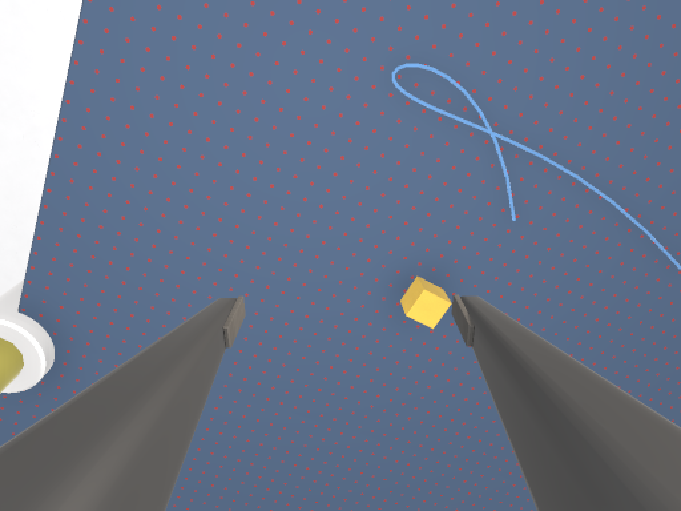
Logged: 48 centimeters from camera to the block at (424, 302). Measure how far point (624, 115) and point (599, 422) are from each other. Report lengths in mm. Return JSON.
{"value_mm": 488}
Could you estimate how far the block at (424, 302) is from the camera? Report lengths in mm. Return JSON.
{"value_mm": 480}
